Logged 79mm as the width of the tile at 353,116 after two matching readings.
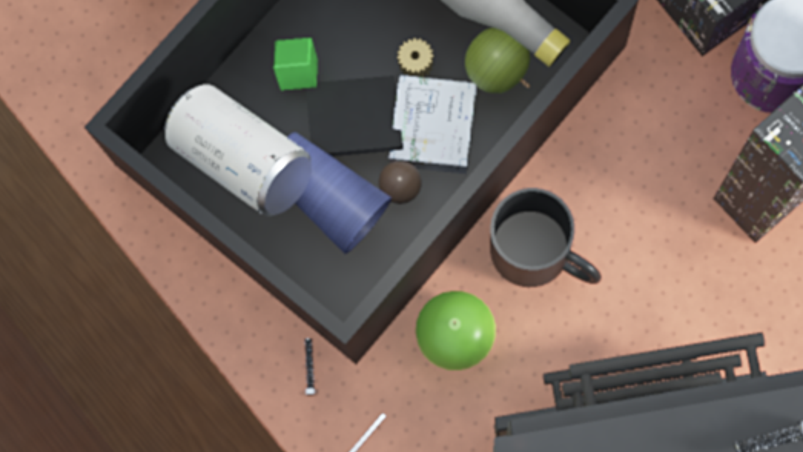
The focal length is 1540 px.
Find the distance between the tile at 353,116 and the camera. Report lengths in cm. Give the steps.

Physical span ≈ 7.9 cm, as given
Opposite edges: (310, 120), (394, 113)
Span in pixels = sqrt((394 - 310)^2 + (120 - 113)^2) = 84 px
Distance = focal length * physical span / span in pixels = 1540 * 7.9 / 84 = 144.8 cm
